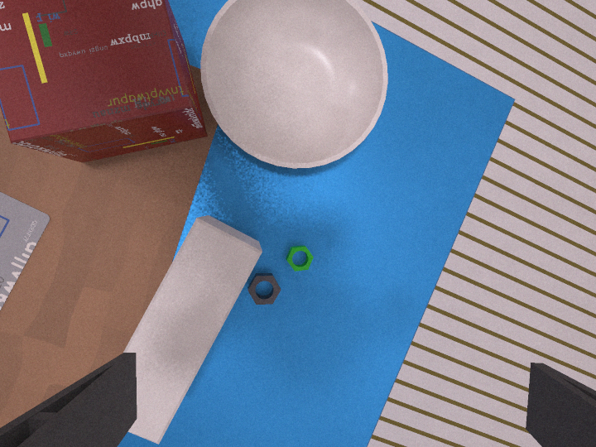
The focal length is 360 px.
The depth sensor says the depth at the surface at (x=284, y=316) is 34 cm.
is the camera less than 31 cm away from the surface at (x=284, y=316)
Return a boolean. false
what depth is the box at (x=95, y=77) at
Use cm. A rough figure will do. 22 cm
